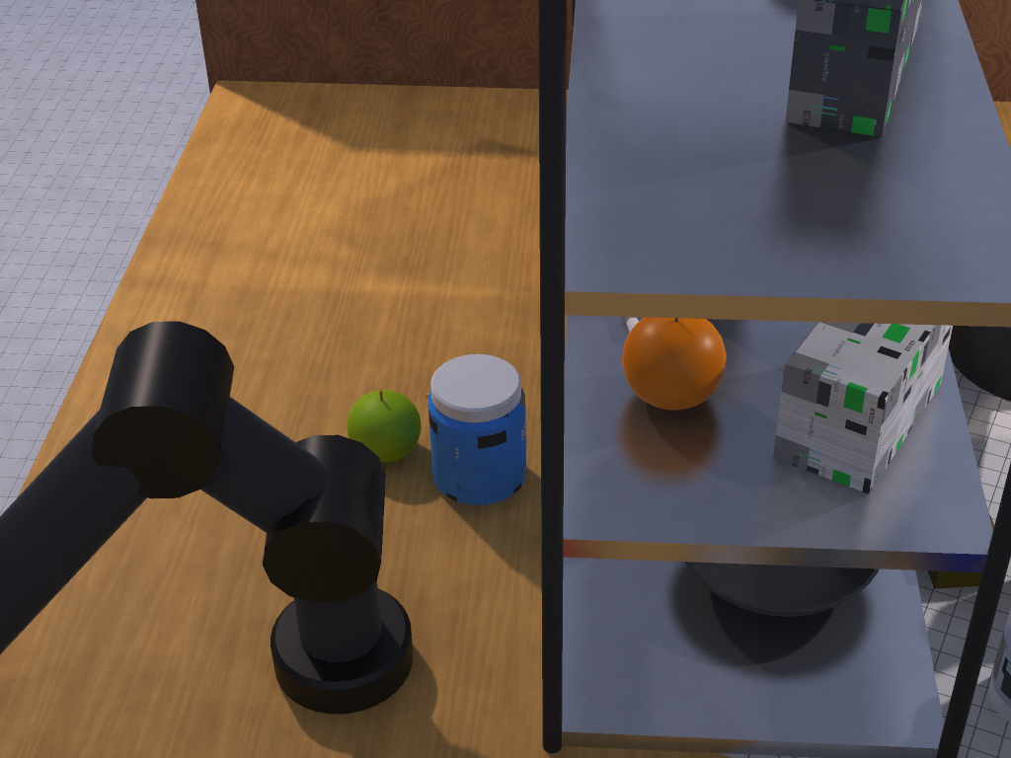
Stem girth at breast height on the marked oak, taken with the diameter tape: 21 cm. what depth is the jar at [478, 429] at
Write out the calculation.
Physical size ≈ 12.4 cm
Endpoints: (477, 354), (477, 504)
Size in pixels = 504 − 354 = 150 px
Focal length ≈ 1550 px
Depth = focal length × physical size / size in pixels = 1550 × 12.4 / 150 = 128.1 cm
